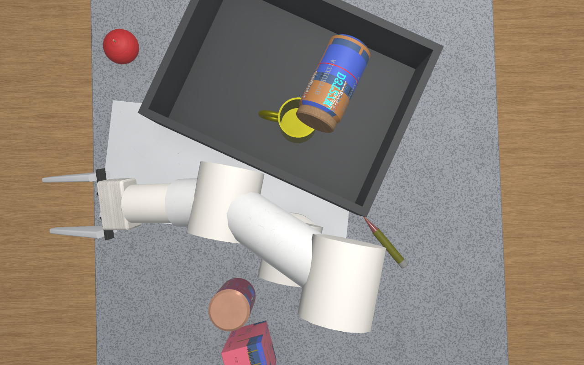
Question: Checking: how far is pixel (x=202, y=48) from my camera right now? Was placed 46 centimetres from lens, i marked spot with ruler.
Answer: That's 46 centimetres.

